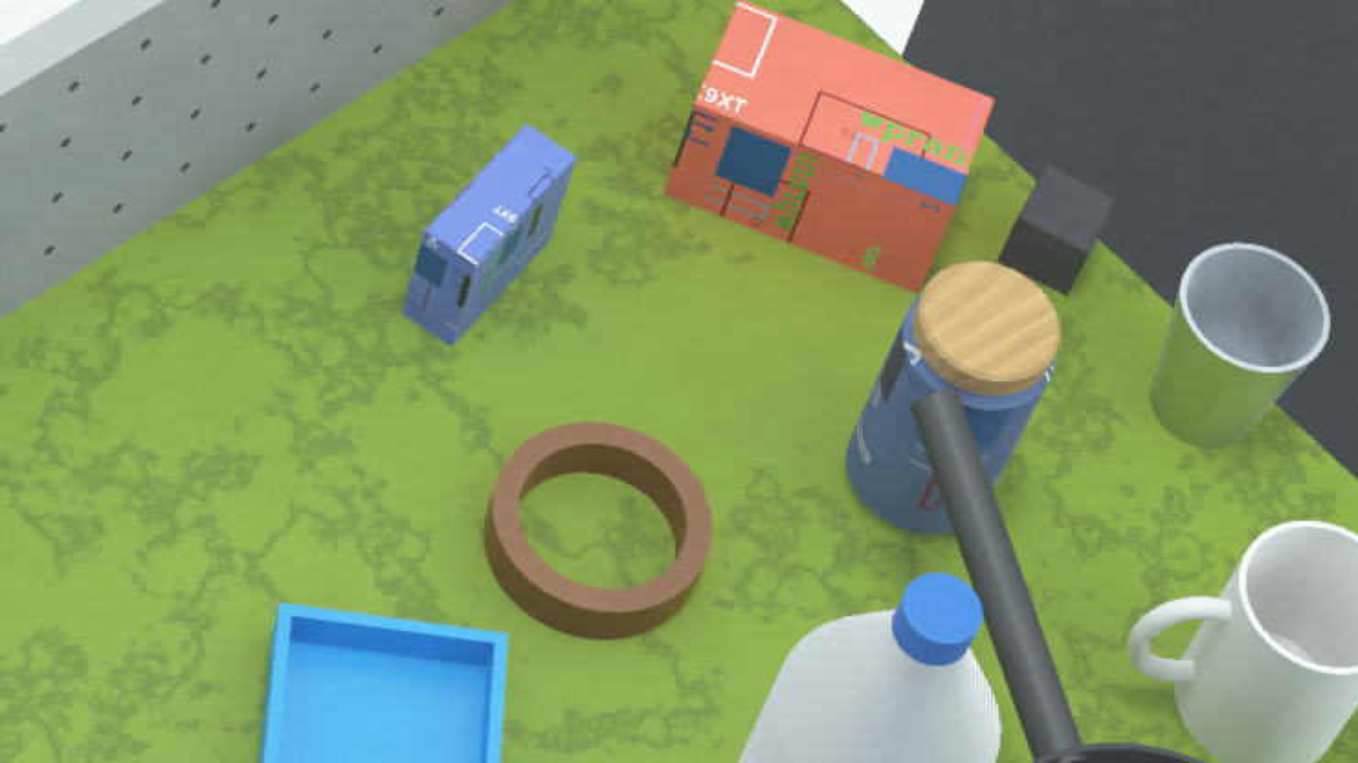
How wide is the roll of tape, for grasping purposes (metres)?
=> ~0.1 m.
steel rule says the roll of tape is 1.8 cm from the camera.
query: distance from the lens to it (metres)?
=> 1.8 cm can't be right. It looks like about 1.8 m.
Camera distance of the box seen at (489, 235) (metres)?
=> ~1.84 m.
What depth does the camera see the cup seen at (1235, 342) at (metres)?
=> ~1.97 m.
